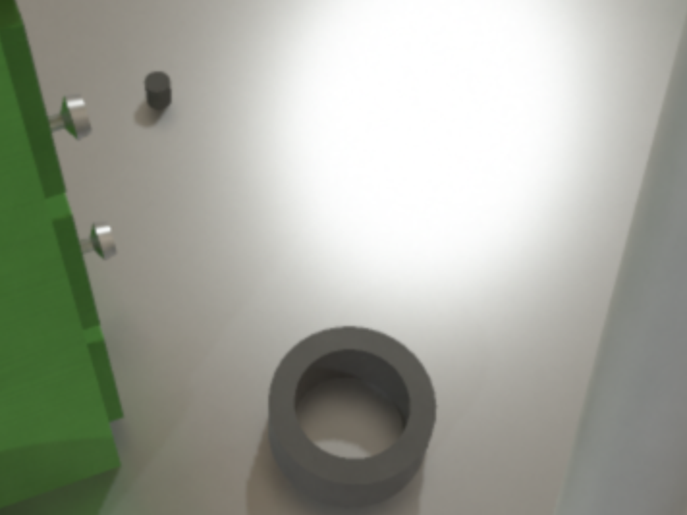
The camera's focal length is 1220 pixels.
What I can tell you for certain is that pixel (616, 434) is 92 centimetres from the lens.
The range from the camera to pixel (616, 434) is 92 centimetres.
